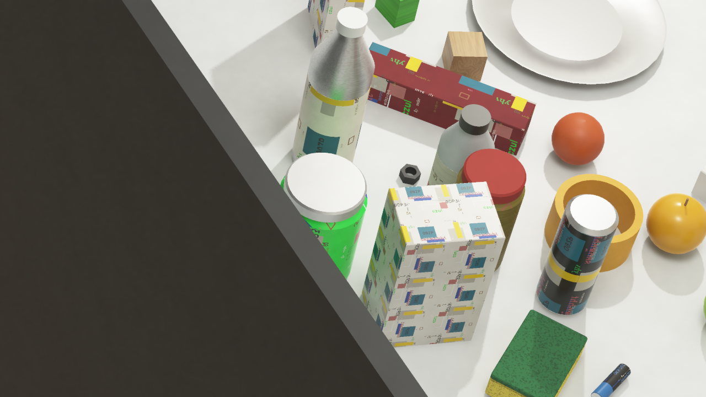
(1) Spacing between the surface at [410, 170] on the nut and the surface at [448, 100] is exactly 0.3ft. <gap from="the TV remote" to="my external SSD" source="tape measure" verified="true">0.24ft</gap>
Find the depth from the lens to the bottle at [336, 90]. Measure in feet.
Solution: About 6.7ft.
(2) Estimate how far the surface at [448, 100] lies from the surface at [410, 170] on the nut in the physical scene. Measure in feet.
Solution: 0.3ft.
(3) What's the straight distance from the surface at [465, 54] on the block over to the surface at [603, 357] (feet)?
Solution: About 1.3ft.
